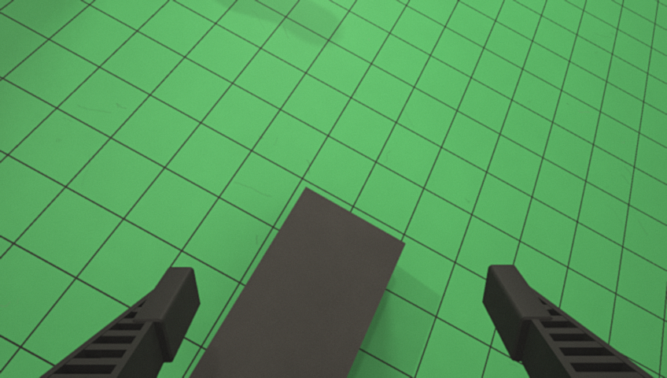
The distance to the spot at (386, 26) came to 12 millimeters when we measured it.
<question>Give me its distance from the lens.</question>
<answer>That 12 millimeters doesn't fit this picture. I'd estimate 279 millimeters.</answer>
